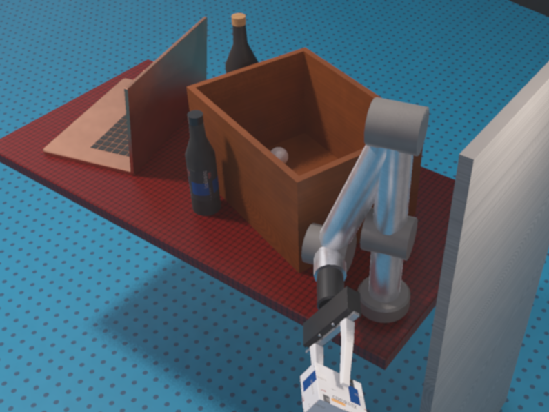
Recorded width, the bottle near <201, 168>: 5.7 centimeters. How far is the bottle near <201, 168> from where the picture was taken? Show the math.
Real size = 5.7 cm (from the question)
Edges: (186, 165), (215, 160)
Size in pixels = √((215 − 186)² + (165 − 160)²) = 29 px
Focal length ≈ 730 px
Depth = focal length × real size ÷ size in pixels = 730 × 5.7 ÷ 29 = 143.5 cm
